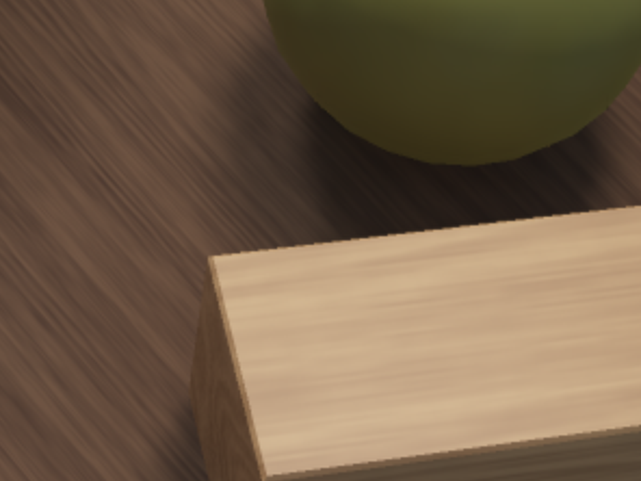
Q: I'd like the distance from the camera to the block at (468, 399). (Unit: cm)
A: 46.7 centimeters
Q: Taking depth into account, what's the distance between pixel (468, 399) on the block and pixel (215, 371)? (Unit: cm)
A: 4.5 centimeters
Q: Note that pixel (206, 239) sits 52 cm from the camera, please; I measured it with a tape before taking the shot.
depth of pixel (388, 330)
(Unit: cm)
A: 46.1 centimeters
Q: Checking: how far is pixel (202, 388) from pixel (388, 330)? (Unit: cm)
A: 4.1 centimeters
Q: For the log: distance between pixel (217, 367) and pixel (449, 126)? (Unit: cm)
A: 6.5 centimeters
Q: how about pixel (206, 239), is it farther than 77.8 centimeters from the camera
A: no
